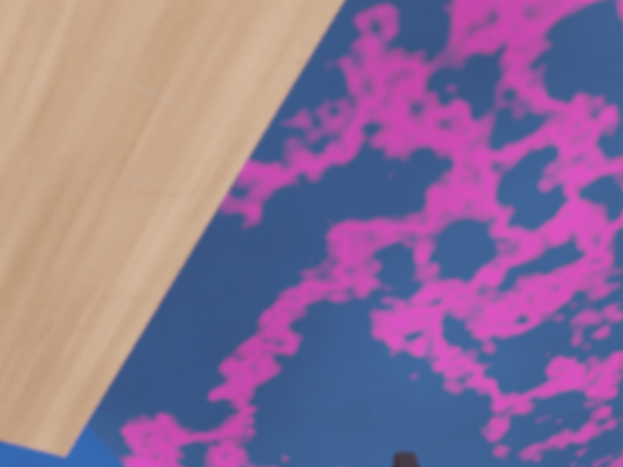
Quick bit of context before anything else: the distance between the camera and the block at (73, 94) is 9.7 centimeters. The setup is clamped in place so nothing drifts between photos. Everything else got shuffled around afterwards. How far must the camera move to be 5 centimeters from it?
4.7 centimeters
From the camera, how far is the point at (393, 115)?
Approx. 14.1 centimeters
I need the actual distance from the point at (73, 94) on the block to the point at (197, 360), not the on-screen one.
Approx. 8.1 centimeters
